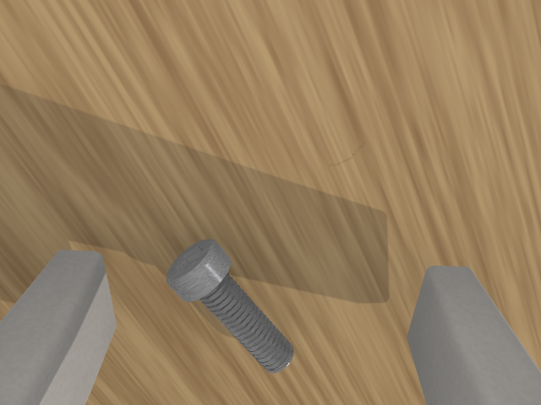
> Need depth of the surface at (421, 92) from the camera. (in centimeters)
The surface at (421, 92) sits about 8.7 cm away.
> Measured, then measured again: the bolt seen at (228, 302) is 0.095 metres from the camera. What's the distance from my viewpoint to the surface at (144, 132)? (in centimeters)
The camera is 9 cm from the surface at (144, 132).
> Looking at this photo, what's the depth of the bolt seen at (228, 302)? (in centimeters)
The camera is 9.5 cm from the bolt seen at (228, 302).
